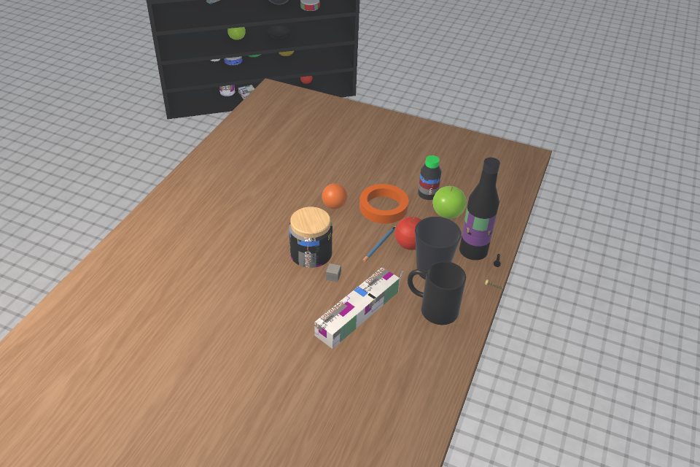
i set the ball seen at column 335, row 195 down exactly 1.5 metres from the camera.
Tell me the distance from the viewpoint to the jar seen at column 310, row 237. Approximately 1.35 metres
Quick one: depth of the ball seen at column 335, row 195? 1.5 metres
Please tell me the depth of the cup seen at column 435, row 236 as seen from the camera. Approximately 1.4 metres
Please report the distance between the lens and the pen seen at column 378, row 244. Approximately 1.45 metres
